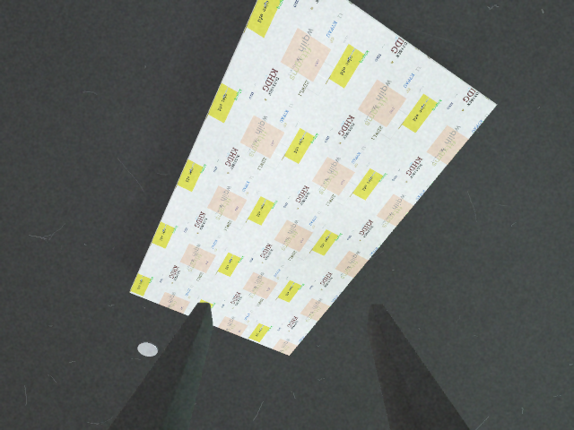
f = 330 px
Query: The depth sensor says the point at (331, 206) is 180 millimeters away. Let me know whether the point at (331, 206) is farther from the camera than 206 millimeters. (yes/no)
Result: no
